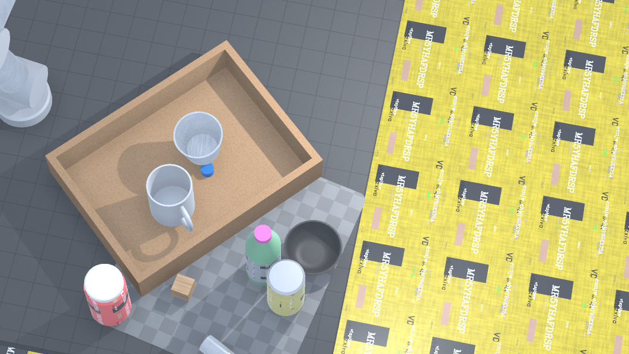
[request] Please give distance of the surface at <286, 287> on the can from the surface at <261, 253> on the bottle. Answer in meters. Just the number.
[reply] 0.07
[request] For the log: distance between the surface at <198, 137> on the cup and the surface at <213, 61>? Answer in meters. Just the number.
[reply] 0.15
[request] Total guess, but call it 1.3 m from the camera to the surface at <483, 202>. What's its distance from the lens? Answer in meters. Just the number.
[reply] 3.76
